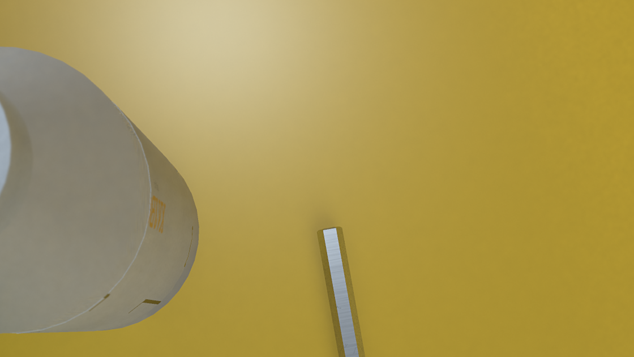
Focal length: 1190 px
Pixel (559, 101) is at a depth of 322 millimetres.
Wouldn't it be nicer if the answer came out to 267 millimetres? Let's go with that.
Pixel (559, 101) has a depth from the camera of 322 millimetres.
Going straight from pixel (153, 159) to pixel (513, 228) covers 114 millimetres.
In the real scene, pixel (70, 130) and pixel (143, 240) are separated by 37 millimetres, point to point.
